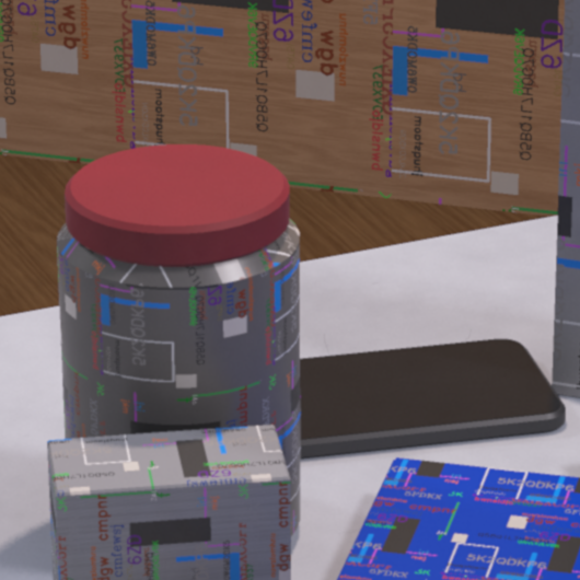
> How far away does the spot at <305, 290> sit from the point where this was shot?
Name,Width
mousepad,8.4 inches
Somewhere near 52.2 inches.
